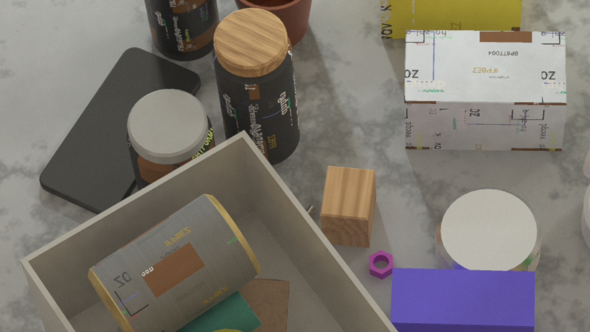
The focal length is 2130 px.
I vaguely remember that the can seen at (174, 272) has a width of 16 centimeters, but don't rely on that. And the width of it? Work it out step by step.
Depth ≈ 157.3 cm
Opposite edges: (147, 230), (202, 313)
Apparent size = √((202 - 147)² + (313 - 230)²) = 100 px
True size = depth · apparent size / focal length = 157.3 · 100 / 2130 = 7.4 cm
